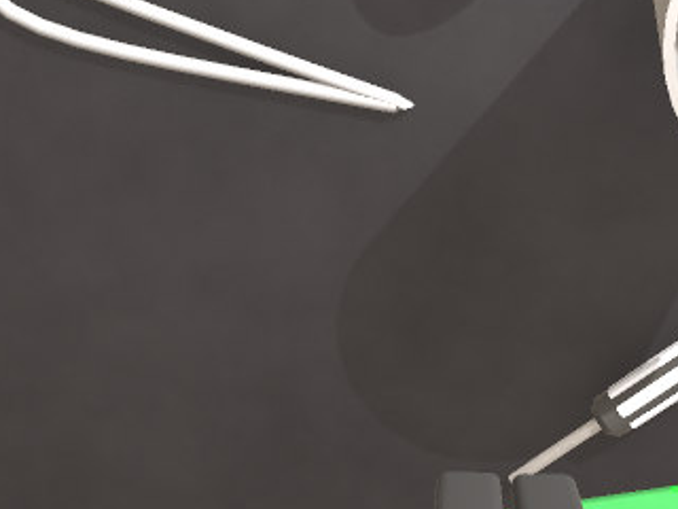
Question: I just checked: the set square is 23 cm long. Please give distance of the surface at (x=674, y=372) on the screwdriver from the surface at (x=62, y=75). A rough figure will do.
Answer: About 24 cm

